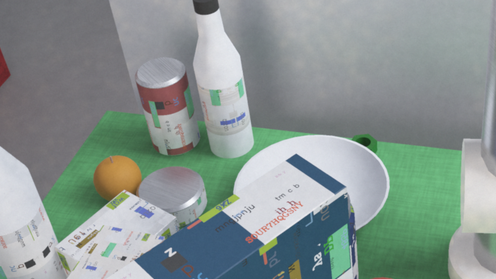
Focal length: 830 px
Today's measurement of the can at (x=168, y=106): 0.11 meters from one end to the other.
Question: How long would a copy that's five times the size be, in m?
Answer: 0.55 meters.

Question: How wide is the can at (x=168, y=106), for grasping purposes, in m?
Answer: Roughly 0.05 meters.

